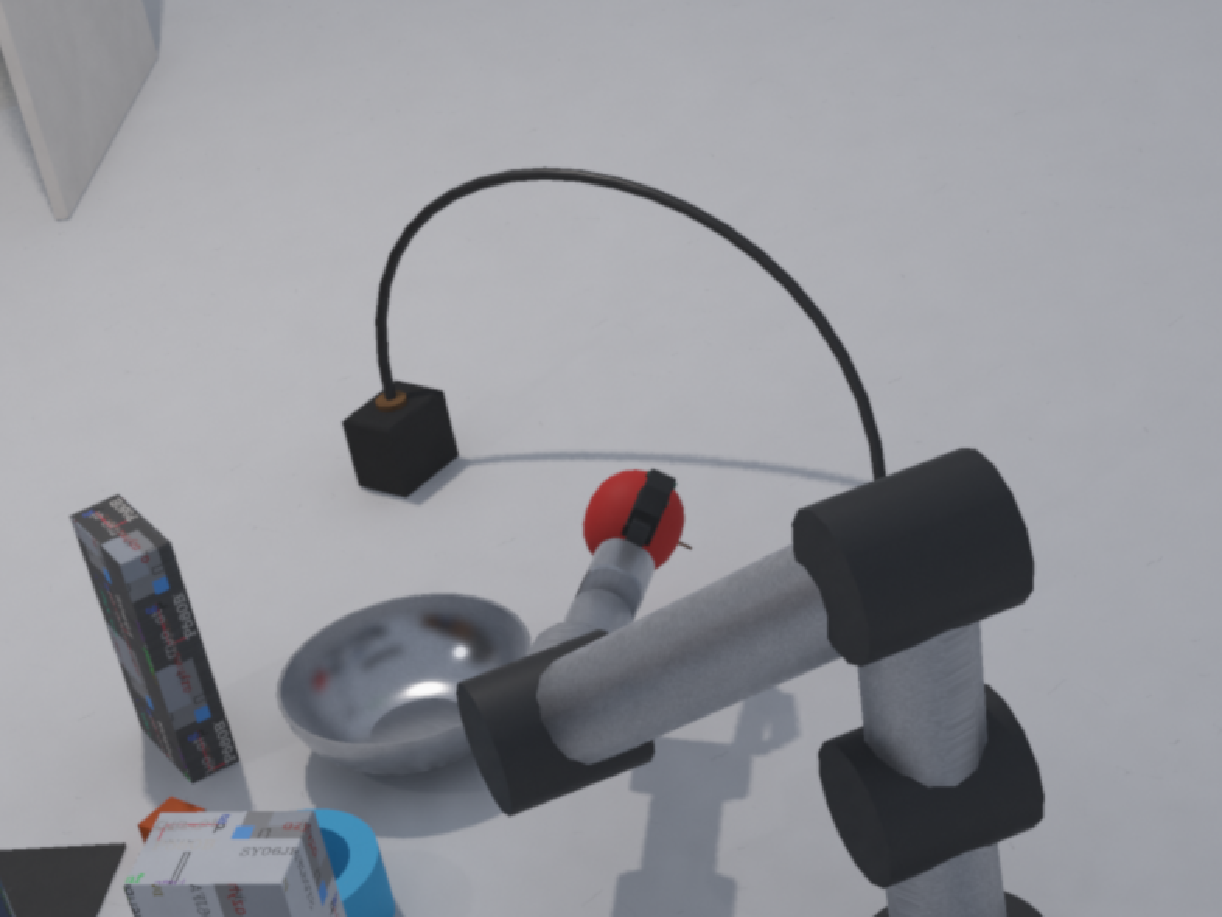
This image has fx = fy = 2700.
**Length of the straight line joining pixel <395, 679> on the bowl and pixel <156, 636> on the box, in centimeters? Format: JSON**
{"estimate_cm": 19}

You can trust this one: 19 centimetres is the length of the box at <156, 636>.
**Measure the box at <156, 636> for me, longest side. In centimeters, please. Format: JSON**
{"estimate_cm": 19}

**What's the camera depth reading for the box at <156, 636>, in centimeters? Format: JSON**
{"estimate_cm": 168}

